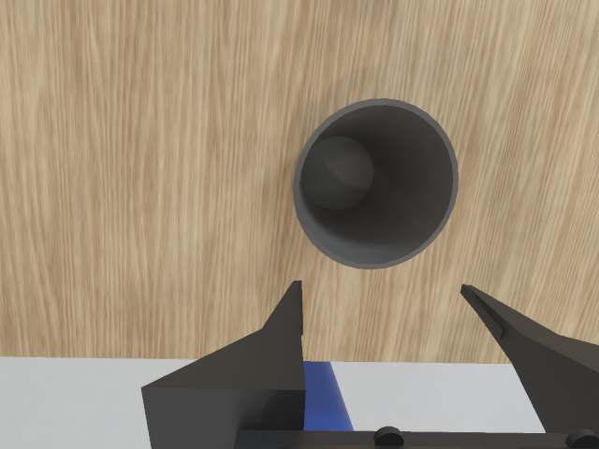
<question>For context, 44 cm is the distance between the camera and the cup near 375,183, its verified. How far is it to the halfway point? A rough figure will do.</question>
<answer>That comes to 22 cm.</answer>
